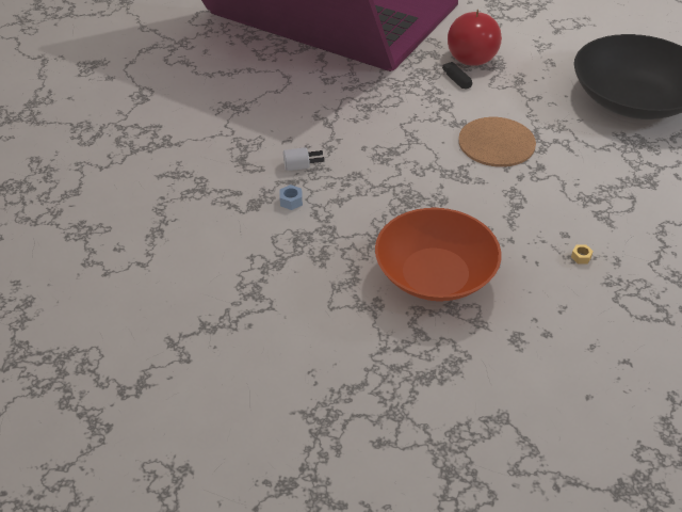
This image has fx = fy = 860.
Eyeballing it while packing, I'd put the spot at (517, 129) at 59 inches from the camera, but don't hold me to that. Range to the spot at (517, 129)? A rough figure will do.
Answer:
43 inches
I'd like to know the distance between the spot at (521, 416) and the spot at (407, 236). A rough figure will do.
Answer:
10 inches
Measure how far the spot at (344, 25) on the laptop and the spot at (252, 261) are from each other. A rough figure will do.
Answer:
15 inches
